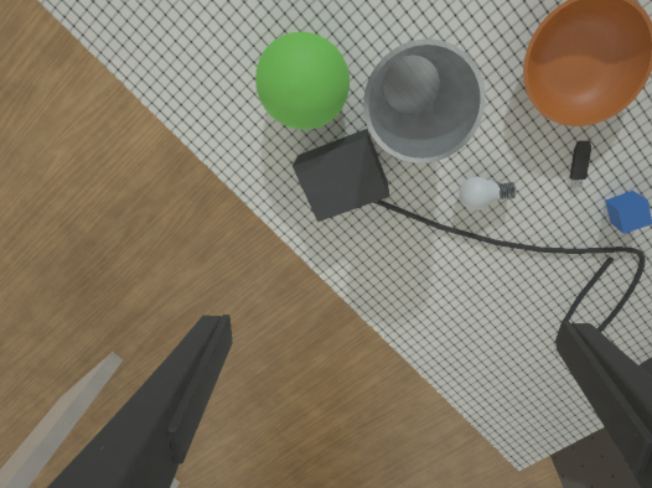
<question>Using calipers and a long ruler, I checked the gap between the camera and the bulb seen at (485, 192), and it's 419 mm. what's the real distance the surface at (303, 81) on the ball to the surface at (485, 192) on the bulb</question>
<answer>It comes to 194 mm.</answer>
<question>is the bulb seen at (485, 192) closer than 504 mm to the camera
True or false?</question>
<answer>True.</answer>
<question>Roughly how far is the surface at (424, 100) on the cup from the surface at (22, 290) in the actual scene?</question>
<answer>Straight line: 1600 mm.</answer>
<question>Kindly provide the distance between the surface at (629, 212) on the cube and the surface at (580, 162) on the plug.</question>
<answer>I get 64 mm.</answer>
